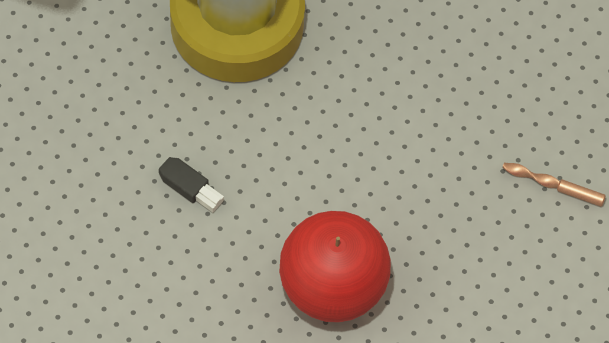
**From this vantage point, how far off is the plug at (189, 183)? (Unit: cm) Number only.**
164

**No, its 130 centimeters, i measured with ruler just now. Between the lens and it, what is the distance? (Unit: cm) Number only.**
130

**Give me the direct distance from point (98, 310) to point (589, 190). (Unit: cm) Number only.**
27

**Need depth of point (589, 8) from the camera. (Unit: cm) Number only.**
137

